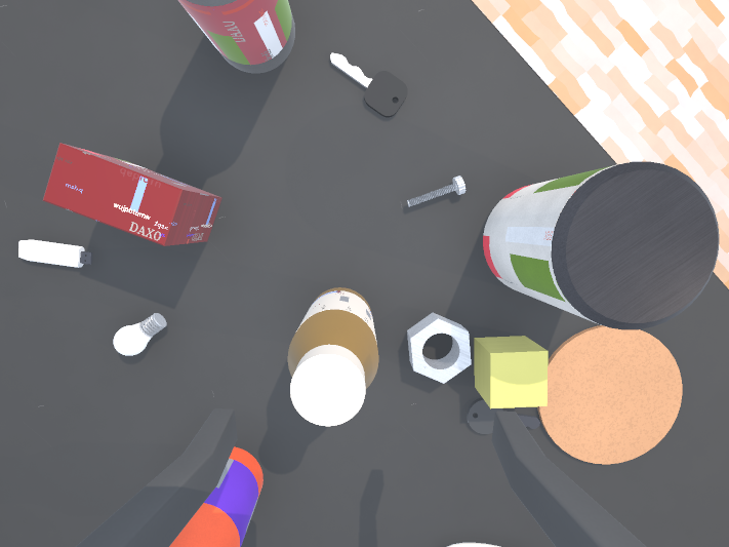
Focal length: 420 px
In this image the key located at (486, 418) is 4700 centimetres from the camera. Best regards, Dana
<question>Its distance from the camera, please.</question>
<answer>4700 centimetres can't be right. It looks like about 30 centimetres.</answer>
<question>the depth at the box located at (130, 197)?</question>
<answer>22 centimetres</answer>
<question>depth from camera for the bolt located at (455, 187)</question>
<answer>28 centimetres</answer>
